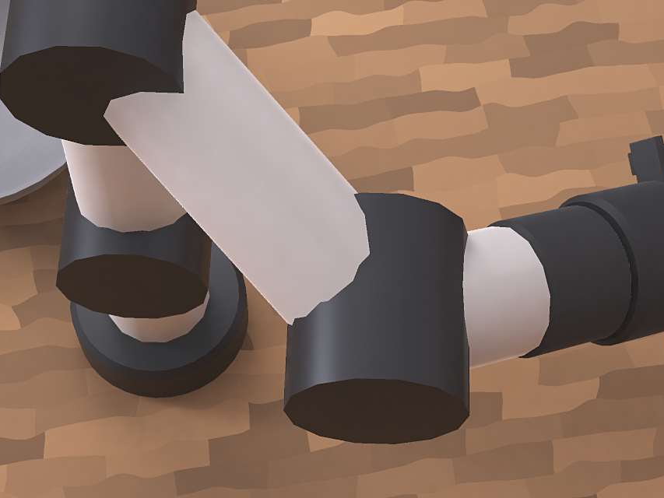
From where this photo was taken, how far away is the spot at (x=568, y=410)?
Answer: Around 92.2cm
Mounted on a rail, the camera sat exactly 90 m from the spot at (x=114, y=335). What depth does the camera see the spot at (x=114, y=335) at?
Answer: About 90.4cm, going by the photo. Is 90 m a typo?
